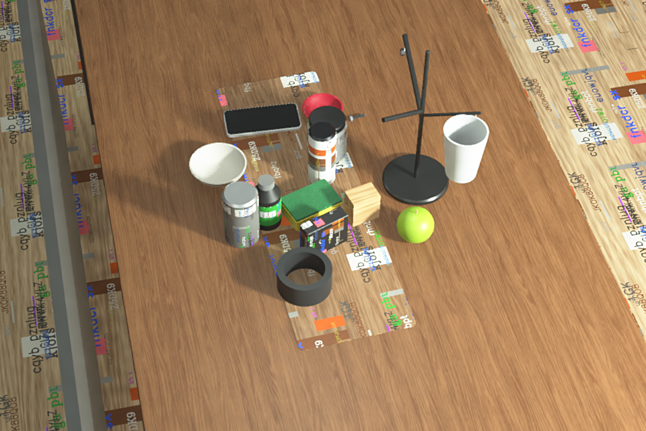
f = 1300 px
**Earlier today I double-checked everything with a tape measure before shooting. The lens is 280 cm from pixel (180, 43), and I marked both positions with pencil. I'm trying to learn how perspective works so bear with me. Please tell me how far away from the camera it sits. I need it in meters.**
2.8 meters

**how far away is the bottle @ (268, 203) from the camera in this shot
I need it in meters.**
2.39 meters

